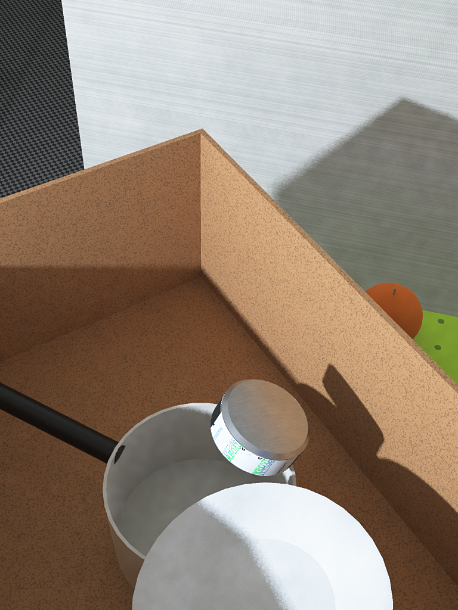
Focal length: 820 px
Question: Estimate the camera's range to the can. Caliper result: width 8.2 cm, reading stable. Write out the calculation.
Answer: Actual size ≈ 8.2 cm (from the question)
Endpoints: (221, 399), (298, 456)
Apparent size = √((298 − 221)² + (456 − 399)²) = 96 px
Distance = focal length × actual size / apparent size = 820 × 8.2 / 96 = 70.0 cm
